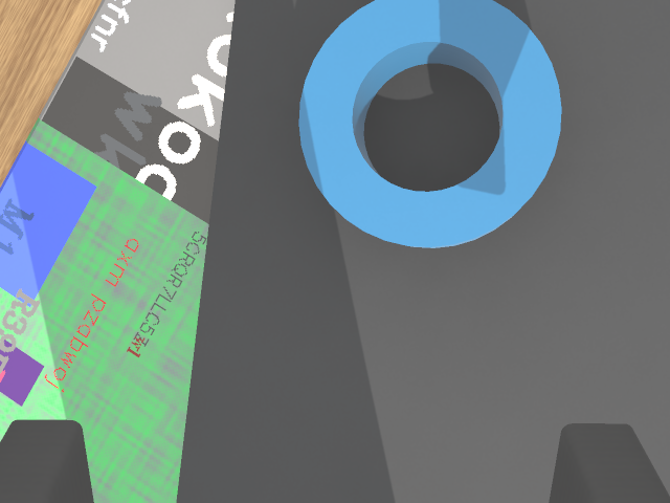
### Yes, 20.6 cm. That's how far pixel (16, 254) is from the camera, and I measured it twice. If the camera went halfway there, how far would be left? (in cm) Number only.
10.3

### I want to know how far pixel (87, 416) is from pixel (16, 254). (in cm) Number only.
4.6

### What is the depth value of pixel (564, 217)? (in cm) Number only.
18.2

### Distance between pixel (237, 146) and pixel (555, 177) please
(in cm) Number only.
7.7

